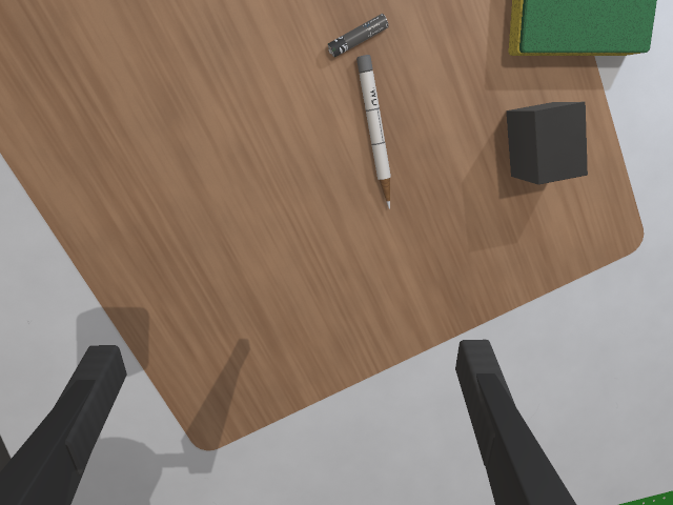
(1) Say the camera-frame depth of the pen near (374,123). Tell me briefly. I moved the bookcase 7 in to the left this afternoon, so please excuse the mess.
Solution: The depth at the pen near (374,123) is 15 in.
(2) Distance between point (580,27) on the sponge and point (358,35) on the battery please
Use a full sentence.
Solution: The Euclidean distance from point (580,27) on the sponge to point (358,35) on the battery measures 6.2 in.
